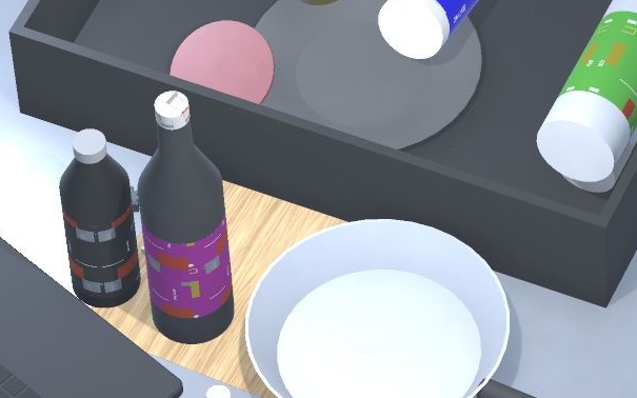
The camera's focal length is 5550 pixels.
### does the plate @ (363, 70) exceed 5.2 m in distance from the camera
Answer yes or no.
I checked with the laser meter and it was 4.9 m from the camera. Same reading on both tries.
no

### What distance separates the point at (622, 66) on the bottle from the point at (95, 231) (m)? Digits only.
0.5

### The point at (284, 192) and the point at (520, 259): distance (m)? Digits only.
0.2

